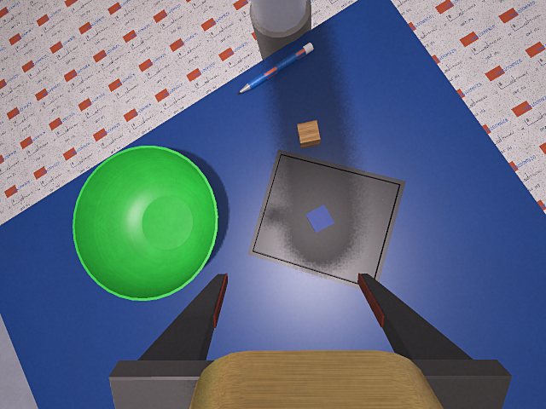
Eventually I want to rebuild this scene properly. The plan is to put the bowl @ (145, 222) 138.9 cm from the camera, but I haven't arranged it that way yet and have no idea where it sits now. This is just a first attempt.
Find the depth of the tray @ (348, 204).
39.6 cm
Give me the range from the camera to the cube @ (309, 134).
38.7 cm
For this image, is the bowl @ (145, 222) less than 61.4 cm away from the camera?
yep
